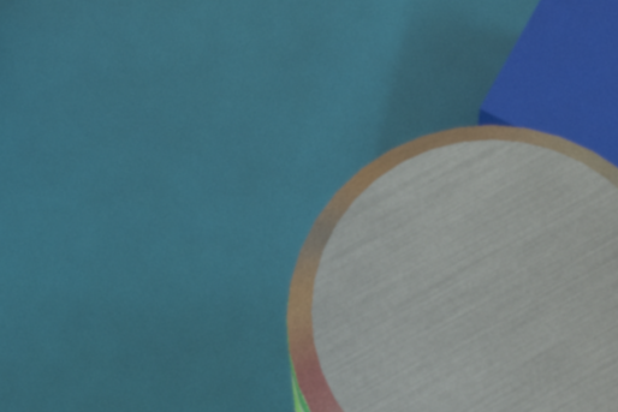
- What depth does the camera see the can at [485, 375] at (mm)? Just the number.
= 418
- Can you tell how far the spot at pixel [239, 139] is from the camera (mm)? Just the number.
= 562
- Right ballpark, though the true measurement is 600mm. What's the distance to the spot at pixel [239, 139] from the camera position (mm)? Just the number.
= 600
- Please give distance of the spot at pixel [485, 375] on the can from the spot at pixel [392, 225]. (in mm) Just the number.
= 31
